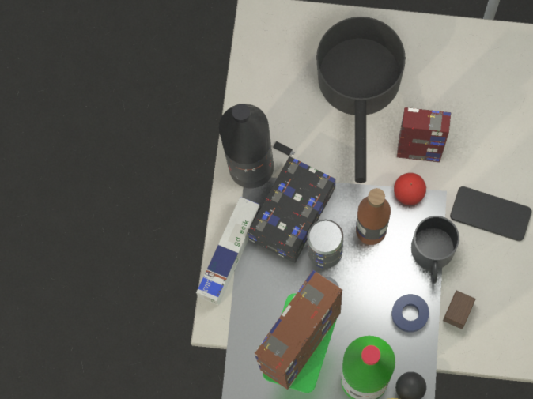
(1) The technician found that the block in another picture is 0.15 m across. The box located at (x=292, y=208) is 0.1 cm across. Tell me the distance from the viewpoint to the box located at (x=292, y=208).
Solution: 2.3 m.
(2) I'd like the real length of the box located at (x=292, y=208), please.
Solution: 0.2 m.
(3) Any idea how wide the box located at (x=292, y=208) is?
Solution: That 0.1 cm doesn't fit this picture. I'd estimate 0.1 m.
